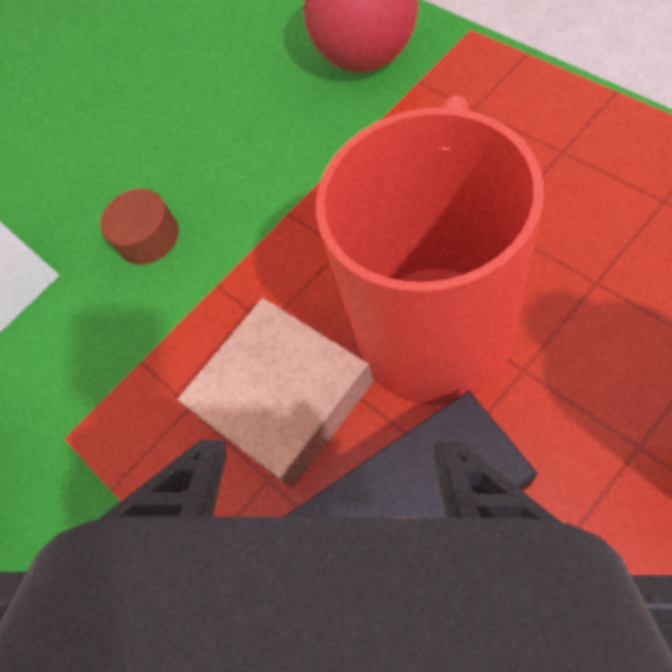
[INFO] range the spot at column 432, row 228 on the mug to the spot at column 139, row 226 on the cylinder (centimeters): 16
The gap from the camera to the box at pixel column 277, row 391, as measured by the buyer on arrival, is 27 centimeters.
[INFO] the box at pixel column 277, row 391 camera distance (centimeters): 27
